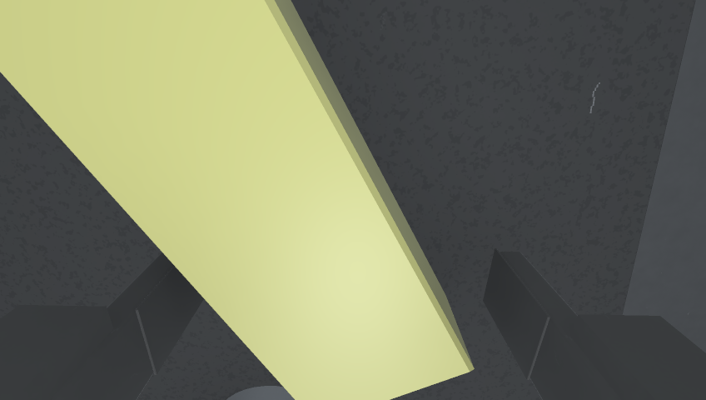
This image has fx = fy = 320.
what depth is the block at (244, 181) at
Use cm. Its depth is about 7 cm.
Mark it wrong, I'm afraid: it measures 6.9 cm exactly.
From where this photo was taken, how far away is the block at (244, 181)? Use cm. That's 6.9 cm.
